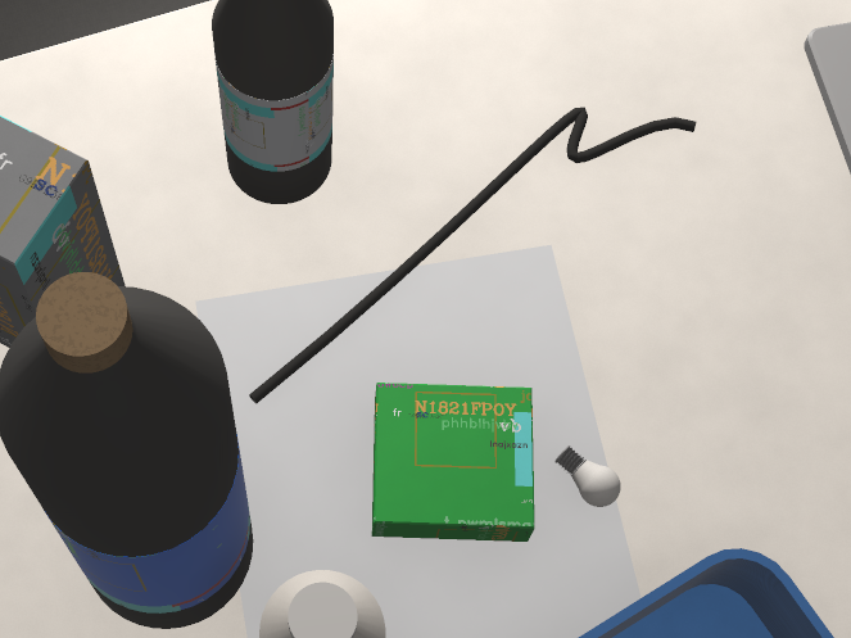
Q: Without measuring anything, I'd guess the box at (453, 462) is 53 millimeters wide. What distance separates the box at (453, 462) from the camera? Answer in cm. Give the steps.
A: Actual size ≈ 8.1 cm
Edge pixels: (374, 459), (533, 464)
Size in pixels = √((533 - 374)² + (464 - 459)²) = 159 px
Focal length ≈ 1530 px
Distance from the camera = focal length · actual size / size in pixels = 1530 · 8.1 / 159 = 77.9 cm
